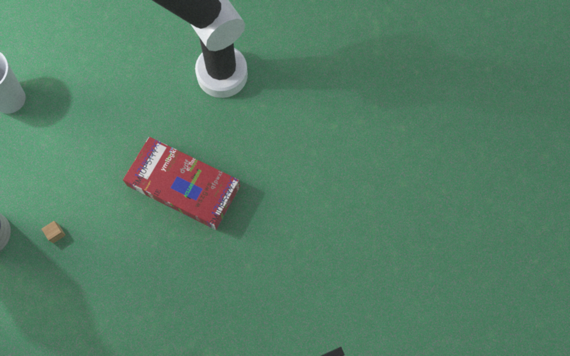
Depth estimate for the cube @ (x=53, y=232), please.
102 cm.
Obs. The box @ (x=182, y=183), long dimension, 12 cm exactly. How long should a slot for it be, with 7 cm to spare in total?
Going by the figure you gave, it's 19 cm.
